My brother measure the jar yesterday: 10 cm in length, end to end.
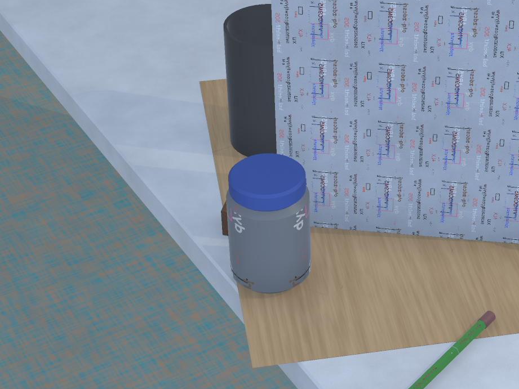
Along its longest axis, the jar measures 10 cm.
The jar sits 91.8 cm from the camera.
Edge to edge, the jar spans 5.8 cm.
